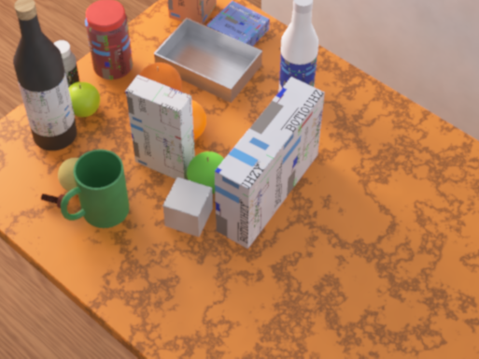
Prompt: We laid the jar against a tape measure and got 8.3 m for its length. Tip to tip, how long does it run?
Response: I think there's been a mix-up: it looks like 0.14 m, not 8.3 m.

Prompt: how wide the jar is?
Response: About 0.07 m.

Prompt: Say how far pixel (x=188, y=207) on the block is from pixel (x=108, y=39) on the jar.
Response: It comes to 0.34 m.

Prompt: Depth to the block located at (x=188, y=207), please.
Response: Roughly 1.46 m from the viewpoint.

